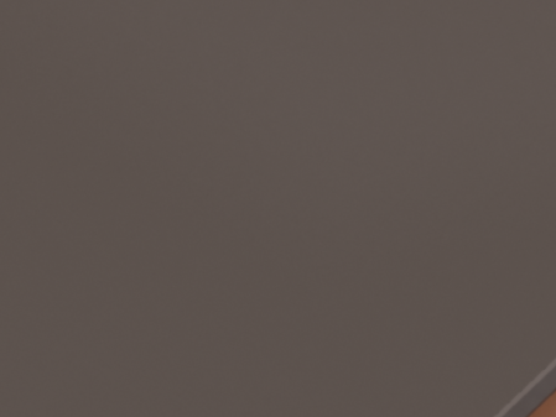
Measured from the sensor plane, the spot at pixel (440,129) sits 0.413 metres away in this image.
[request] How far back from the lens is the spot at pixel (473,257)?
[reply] Seen from the camera, the spot at pixel (473,257) lies at a depth of 0.411 metres.
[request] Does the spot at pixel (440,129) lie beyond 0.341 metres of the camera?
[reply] yes
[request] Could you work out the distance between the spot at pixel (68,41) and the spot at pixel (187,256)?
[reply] The 3D distance between the spot at pixel (68,41) and the spot at pixel (187,256) comes to 0.022 metres.
